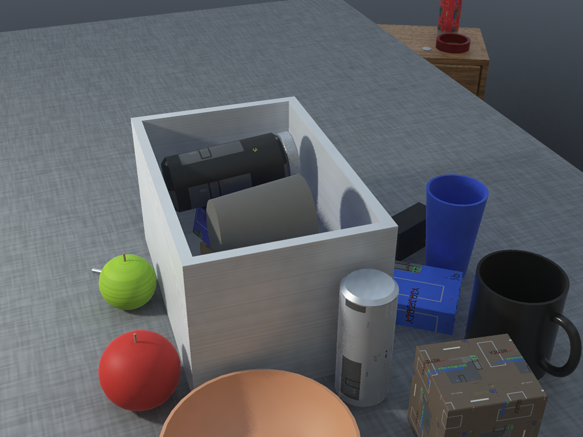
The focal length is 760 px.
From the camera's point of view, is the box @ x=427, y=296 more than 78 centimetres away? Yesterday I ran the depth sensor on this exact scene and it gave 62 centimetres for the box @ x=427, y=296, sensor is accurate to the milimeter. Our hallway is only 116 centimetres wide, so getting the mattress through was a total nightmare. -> No.
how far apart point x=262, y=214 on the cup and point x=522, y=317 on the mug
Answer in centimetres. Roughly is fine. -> 20
